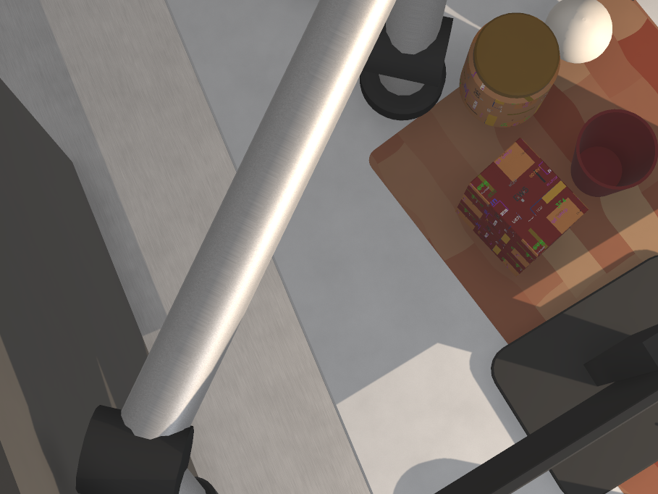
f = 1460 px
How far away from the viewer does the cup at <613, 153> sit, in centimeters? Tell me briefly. Roughly 145.8 cm.
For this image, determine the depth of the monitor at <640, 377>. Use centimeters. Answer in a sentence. That's 120.8 cm.
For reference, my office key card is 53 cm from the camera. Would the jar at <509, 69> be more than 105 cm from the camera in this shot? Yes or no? Yes
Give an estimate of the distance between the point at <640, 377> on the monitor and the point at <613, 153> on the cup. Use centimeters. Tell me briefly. Around 32.2 cm.
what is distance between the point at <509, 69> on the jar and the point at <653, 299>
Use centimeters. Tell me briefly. Estimated: 27.6 cm.
